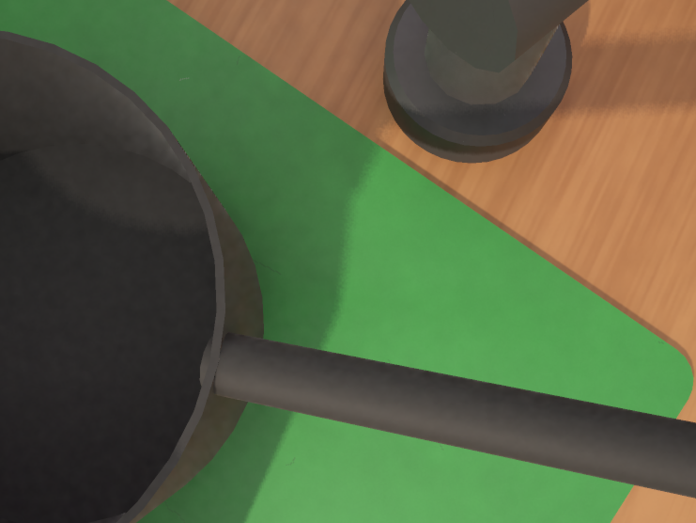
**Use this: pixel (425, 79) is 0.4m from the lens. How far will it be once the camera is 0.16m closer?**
0.24m

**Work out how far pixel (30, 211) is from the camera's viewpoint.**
approx. 0.427m

